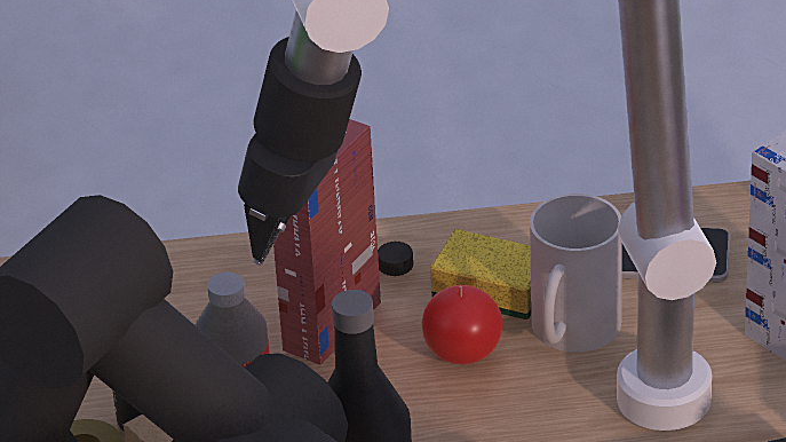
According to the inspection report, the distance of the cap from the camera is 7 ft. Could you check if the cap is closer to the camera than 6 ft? No
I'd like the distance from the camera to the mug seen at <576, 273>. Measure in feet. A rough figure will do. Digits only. 7
